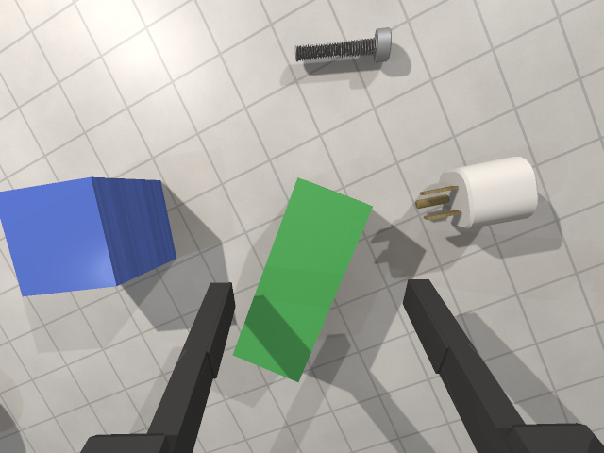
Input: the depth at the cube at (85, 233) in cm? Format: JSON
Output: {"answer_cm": 12.7}
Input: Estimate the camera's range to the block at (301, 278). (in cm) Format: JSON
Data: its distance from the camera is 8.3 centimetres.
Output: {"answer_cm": 8.3}
